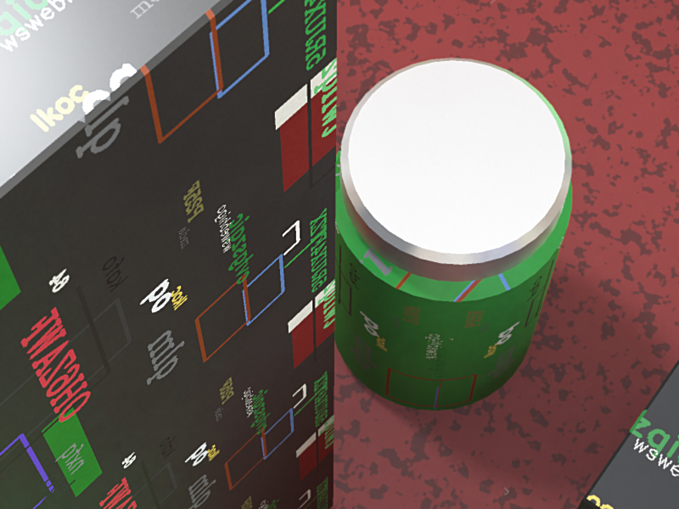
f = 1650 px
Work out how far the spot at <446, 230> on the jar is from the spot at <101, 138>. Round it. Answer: 20cm.
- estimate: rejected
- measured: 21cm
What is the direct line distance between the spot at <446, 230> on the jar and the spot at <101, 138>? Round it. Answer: 21cm.
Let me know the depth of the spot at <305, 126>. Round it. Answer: 27cm.
